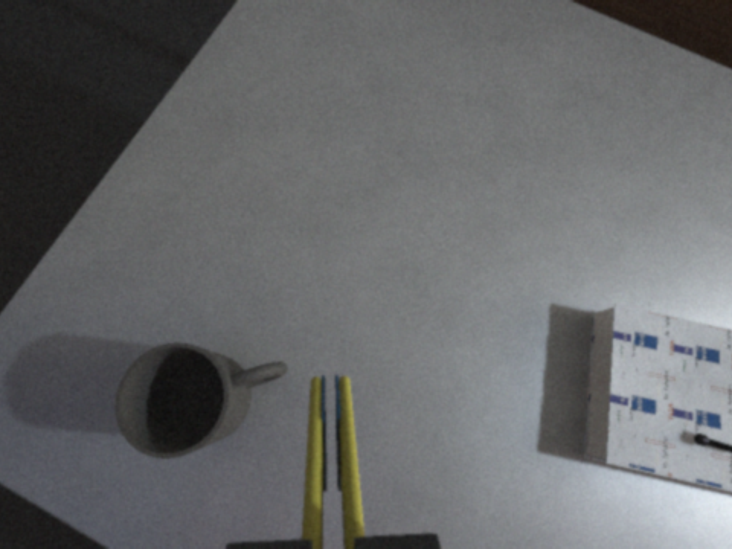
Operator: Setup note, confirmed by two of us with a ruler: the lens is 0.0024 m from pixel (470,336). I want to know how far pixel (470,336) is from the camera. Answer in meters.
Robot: I think there's been a mix-up: it looks like 0.383 m, not 0.0024 m.
